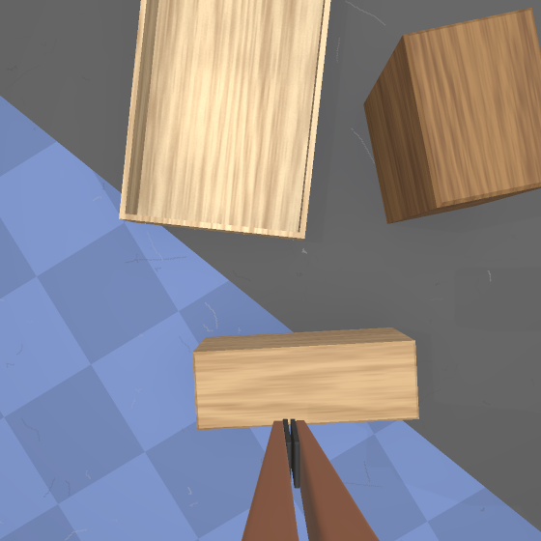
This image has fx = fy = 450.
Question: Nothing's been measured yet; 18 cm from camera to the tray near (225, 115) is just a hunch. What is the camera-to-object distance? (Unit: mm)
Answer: 225 mm.

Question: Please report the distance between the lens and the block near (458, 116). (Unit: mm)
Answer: 155 mm.

